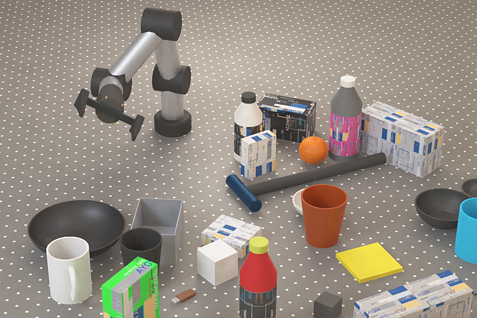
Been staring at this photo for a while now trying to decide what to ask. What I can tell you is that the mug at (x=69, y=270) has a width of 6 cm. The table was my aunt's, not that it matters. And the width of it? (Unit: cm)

6

